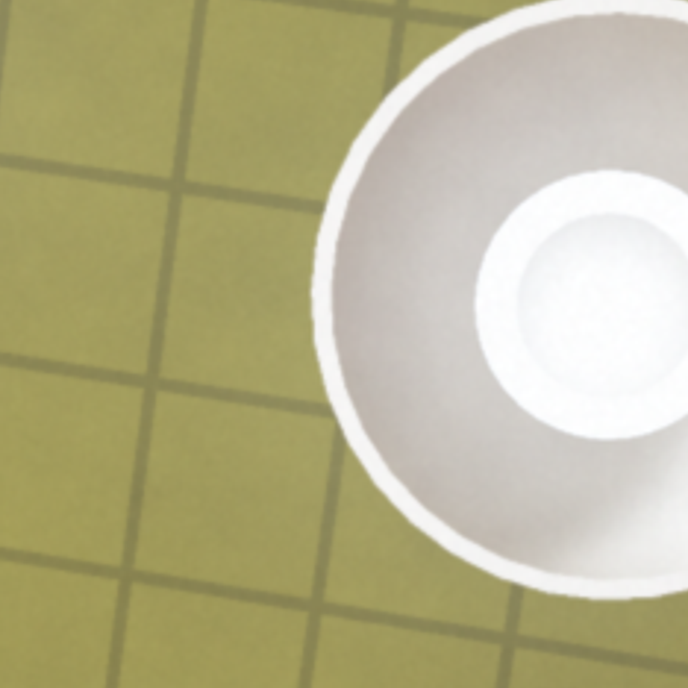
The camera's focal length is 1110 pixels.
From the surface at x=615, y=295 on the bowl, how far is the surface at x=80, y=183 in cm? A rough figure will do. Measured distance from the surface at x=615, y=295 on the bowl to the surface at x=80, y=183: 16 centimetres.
16
